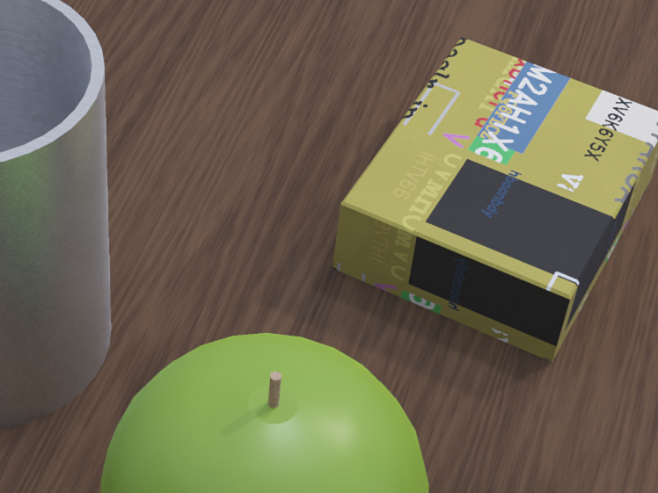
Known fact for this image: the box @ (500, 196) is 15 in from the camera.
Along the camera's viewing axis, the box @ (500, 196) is 15 in out.
